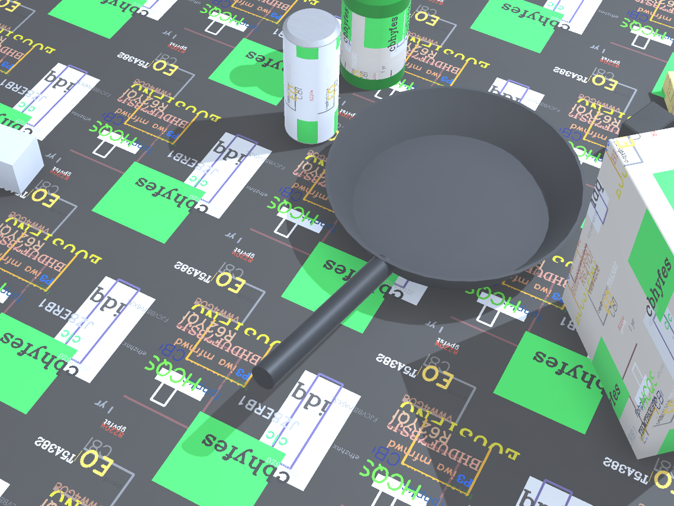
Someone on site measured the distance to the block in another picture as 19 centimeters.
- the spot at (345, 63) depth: 118.7 centimeters
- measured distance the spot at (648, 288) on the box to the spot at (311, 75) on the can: 38.2 centimeters
